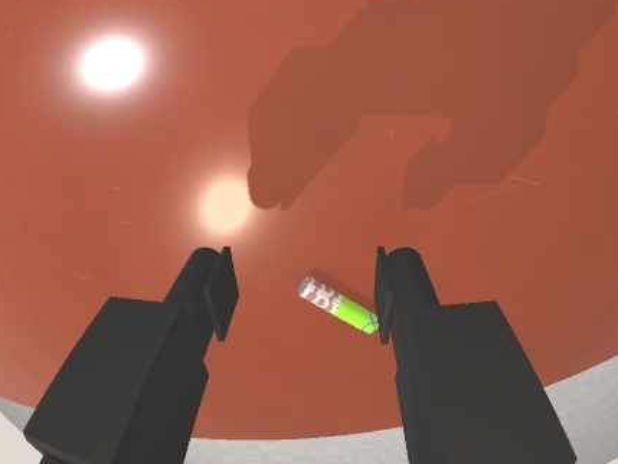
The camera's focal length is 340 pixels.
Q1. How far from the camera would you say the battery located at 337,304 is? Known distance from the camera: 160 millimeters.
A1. 160 millimeters

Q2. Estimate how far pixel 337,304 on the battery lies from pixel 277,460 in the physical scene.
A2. Approximately 2005 millimeters

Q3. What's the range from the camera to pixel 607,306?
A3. Approximately 167 millimeters

